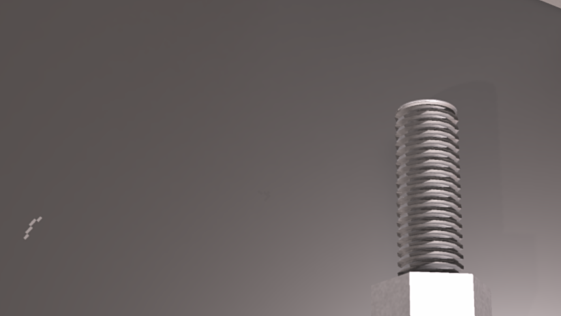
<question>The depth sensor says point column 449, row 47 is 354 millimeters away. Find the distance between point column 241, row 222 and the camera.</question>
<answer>329 millimeters from the camera.</answer>
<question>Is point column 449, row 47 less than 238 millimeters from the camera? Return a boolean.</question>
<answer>False</answer>
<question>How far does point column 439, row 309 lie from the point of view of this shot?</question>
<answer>It's 294 millimeters away.</answer>
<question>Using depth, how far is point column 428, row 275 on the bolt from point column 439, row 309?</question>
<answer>9 millimeters</answer>
